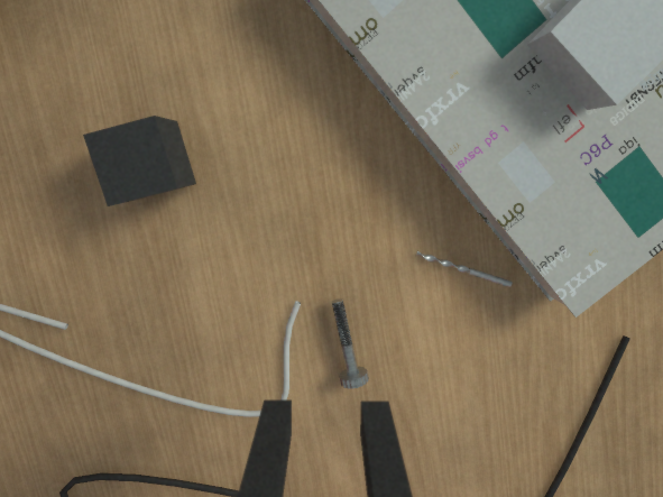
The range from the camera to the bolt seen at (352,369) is 230 mm.
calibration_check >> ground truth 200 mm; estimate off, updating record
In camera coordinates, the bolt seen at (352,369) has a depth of 200 mm.
